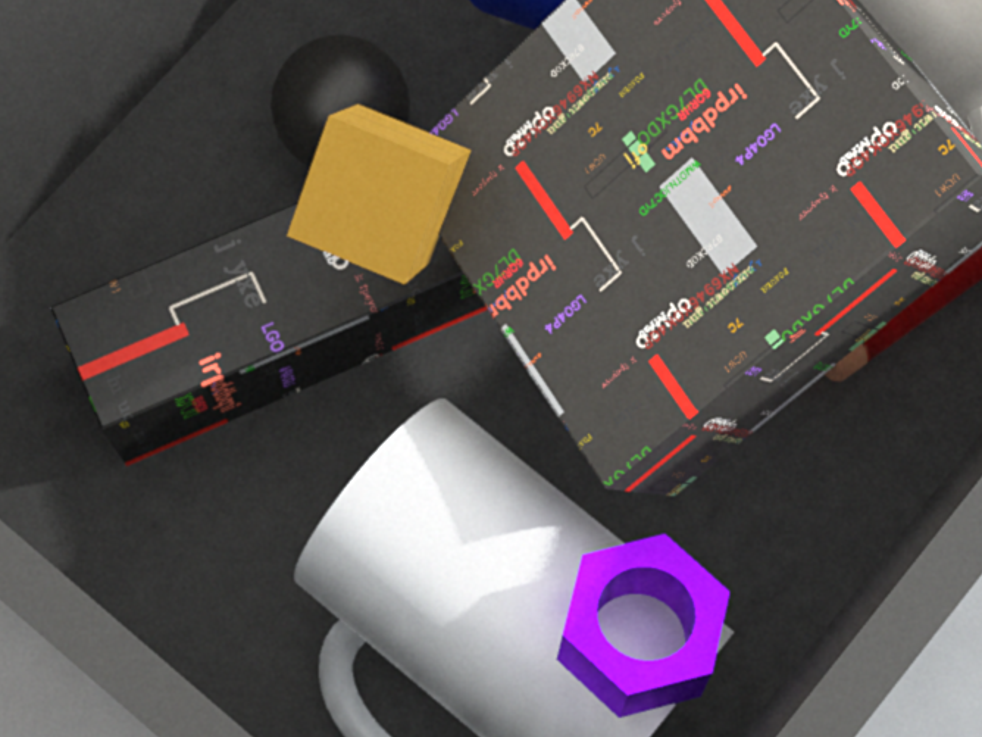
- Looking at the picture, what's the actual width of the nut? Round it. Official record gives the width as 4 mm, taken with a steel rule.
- About 4 centimeters, going by the photo. Is 4 mm a typo?
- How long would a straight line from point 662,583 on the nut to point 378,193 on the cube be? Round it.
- Somewhere around 12 centimeters.
